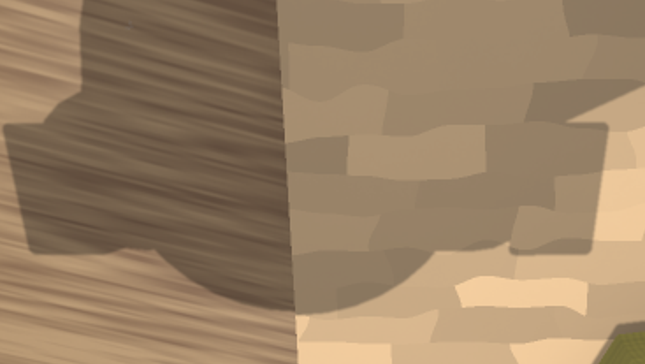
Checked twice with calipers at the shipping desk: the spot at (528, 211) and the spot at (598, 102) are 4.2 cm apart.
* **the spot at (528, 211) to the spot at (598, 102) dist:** 4.2 cm
